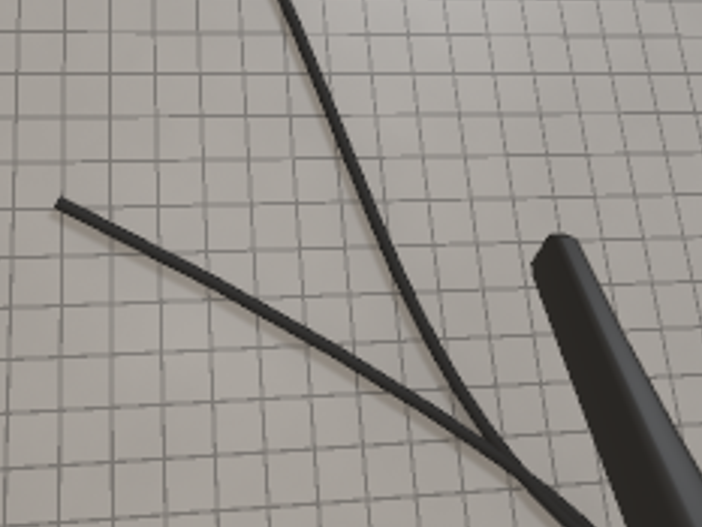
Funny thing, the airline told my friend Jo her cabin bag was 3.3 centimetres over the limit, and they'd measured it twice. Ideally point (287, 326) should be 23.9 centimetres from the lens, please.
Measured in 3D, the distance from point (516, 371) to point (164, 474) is 16.9 centimetres.
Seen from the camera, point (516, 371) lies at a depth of 36.3 centimetres.
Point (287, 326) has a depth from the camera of 32.6 centimetres.
